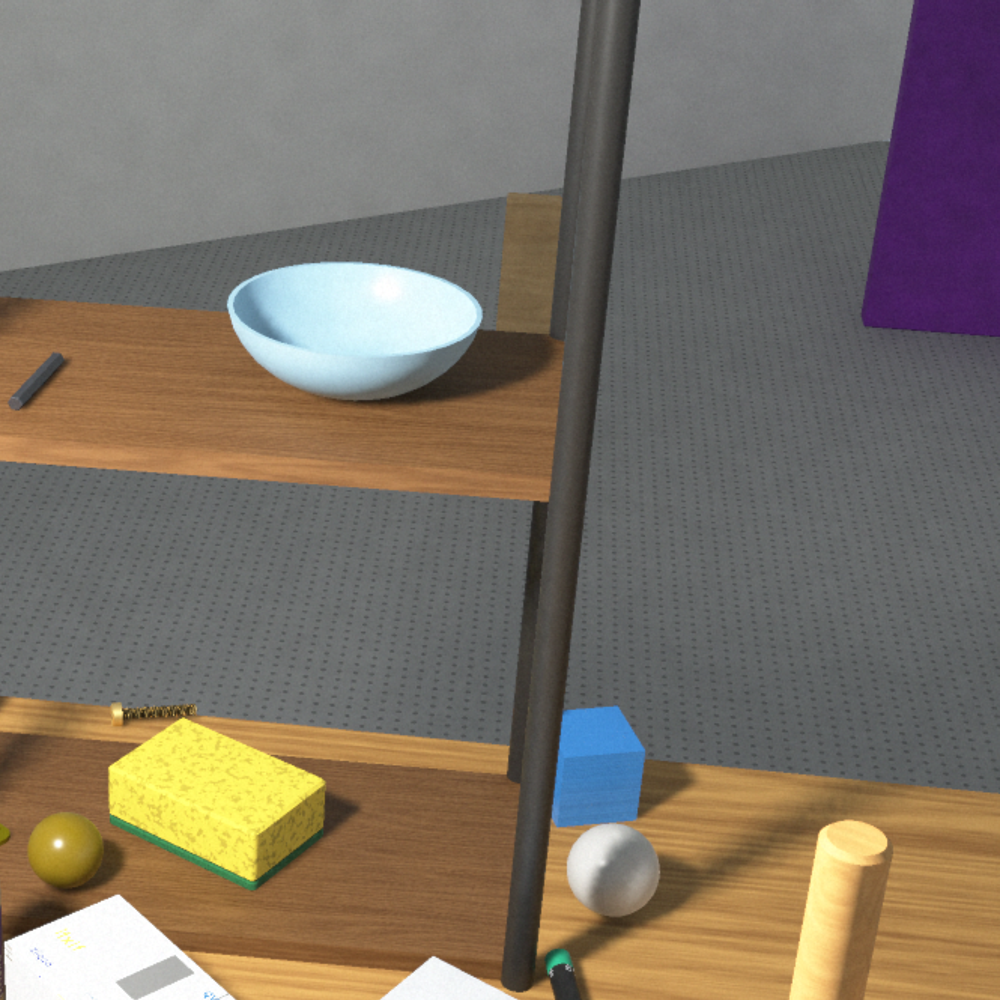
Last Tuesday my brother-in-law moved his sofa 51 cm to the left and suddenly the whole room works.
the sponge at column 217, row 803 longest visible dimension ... 12 cm
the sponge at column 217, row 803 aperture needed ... 8 cm
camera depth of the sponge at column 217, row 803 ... 123 cm
